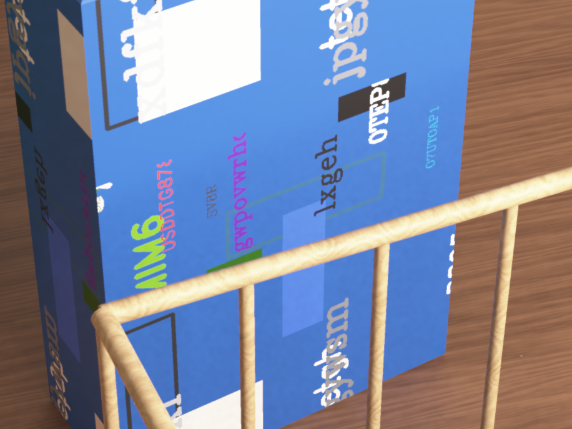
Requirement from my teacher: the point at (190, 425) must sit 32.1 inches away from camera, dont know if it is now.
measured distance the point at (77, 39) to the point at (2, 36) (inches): 14.3
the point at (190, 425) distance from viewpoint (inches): 26.8
